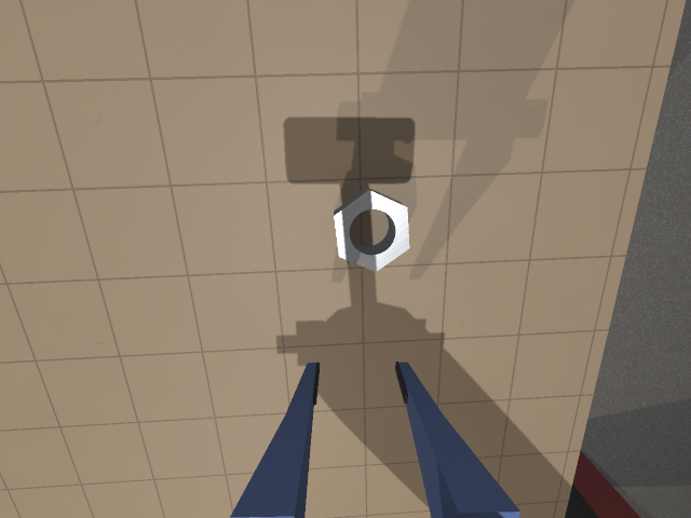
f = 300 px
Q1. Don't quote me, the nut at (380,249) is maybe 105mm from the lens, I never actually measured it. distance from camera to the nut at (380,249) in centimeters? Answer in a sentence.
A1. It's about 16.7 centimeters away.

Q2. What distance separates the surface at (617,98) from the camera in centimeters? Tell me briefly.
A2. 16.4 centimeters from the camera.

